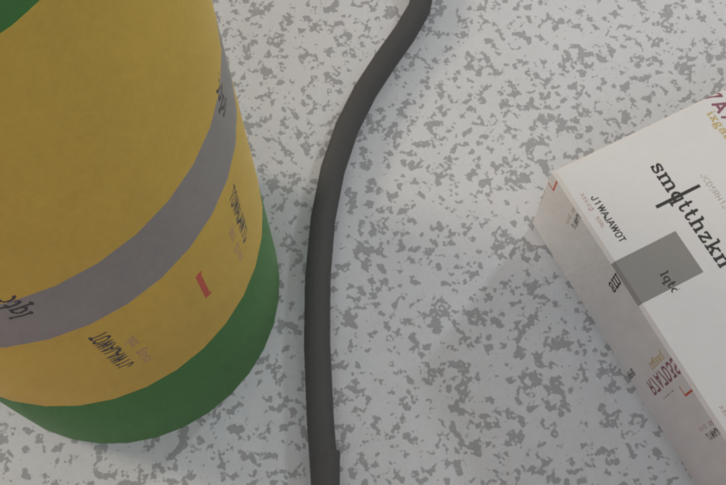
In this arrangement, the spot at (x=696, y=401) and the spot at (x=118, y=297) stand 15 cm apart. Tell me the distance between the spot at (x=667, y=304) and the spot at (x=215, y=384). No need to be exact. Measured in 3D, the distance from the spot at (x=667, y=304) to the spot at (x=215, y=384) is 12 cm.
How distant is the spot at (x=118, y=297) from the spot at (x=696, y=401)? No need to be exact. The direct distance between the spot at (x=696, y=401) and the spot at (x=118, y=297) works out to 15 cm.
